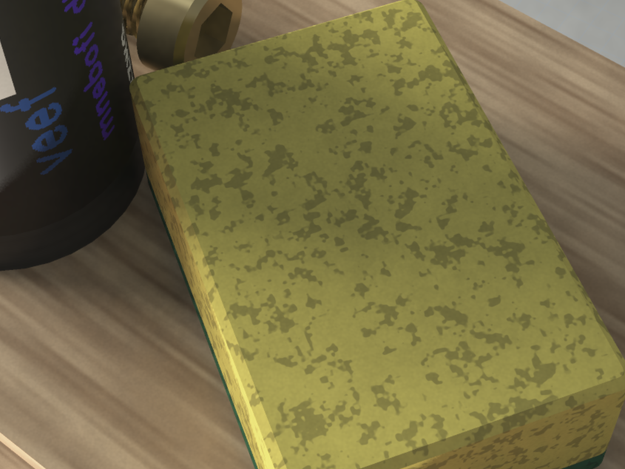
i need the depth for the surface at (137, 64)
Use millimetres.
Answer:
380
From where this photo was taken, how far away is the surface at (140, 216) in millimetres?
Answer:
351
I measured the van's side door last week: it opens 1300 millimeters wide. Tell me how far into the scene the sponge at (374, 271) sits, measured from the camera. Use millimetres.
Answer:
293
